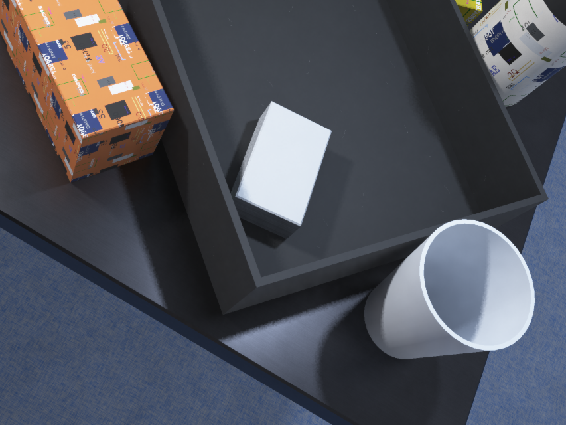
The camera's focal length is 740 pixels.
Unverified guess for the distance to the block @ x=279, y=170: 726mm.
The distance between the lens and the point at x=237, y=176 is 567mm.
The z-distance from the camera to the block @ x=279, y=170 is 550mm.
